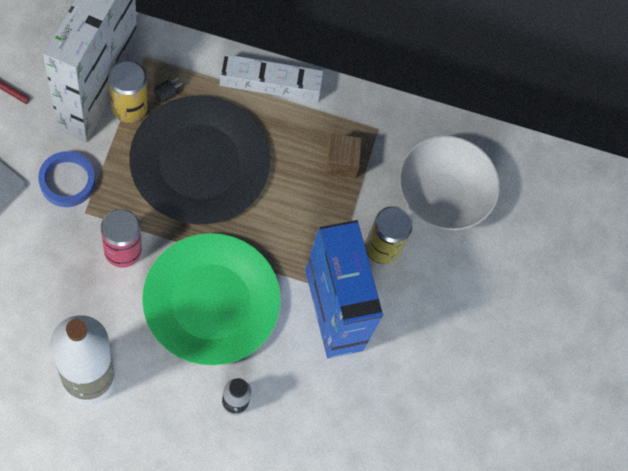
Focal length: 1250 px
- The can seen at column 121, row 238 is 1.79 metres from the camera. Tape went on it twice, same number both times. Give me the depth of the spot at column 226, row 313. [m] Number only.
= 1.87
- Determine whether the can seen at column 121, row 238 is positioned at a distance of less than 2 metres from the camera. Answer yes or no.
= Yes.
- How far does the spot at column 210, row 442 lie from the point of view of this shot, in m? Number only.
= 1.81
